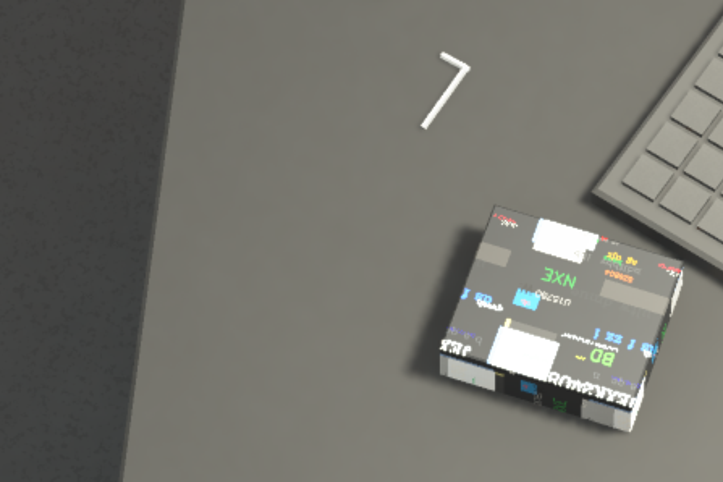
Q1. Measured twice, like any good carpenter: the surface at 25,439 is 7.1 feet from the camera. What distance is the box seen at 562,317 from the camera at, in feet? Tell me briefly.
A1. 5 feet from the camera.

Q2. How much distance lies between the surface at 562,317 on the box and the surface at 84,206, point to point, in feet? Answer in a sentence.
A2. It comes to 2.4 feet.

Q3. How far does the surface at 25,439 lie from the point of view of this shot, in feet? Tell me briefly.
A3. 7.1 feet.

